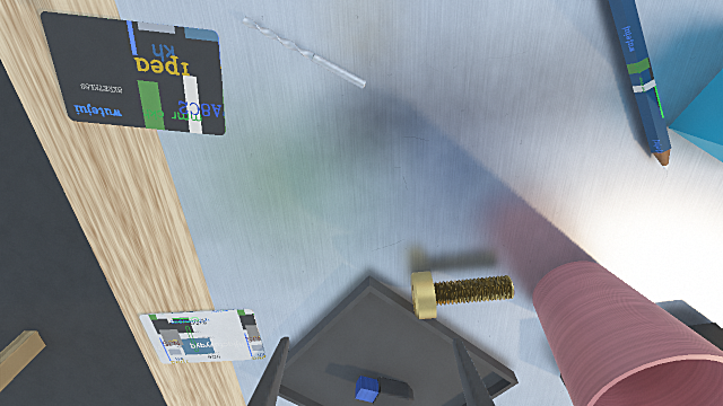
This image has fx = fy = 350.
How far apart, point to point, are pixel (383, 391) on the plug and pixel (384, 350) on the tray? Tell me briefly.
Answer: Approximately 34 mm.
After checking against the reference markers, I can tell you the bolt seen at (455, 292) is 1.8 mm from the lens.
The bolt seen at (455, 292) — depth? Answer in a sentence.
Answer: About 224 mm, going by the photo. Is 1.8 mm a typo?
